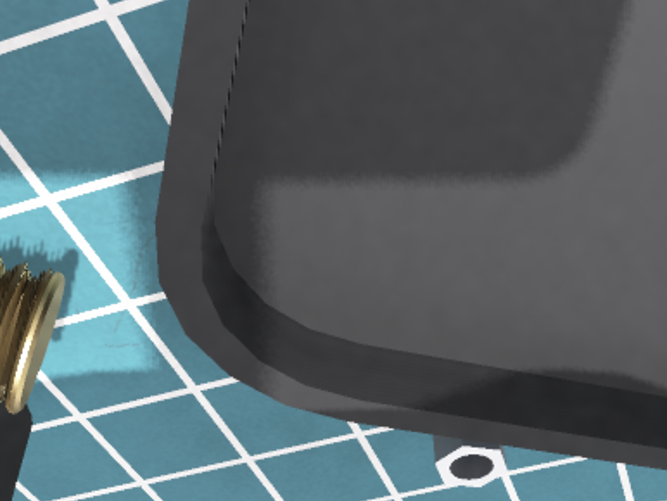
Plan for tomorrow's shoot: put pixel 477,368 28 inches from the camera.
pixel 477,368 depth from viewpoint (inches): 4.2
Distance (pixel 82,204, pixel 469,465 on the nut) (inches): 2.7
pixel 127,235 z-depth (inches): 3.8
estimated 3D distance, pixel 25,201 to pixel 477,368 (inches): 2.3
